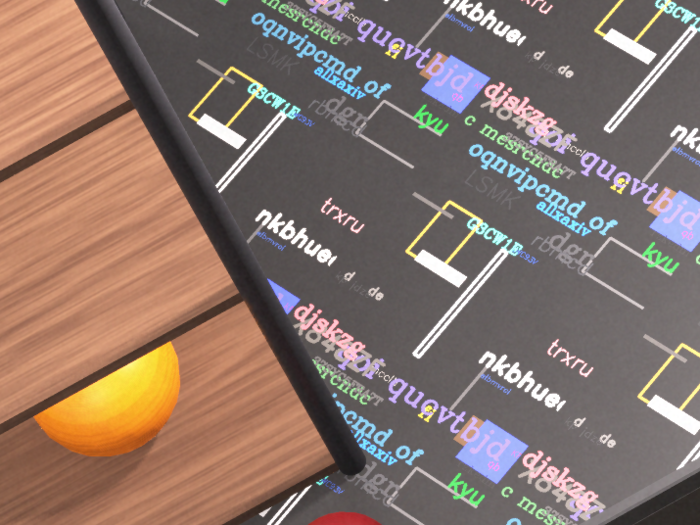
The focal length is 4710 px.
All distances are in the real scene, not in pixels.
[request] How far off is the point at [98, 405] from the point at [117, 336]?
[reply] Estimated: 0.12m.
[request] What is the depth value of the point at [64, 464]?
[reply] Around 2.37m.
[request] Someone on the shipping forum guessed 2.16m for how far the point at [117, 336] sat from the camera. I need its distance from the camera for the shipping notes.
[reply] I'd estimate 2.2m.
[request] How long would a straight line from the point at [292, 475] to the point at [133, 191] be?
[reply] Around 0.19m.
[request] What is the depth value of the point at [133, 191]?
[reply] Roughly 2.24m.
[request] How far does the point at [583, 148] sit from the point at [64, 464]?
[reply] Roughly 0.31m.
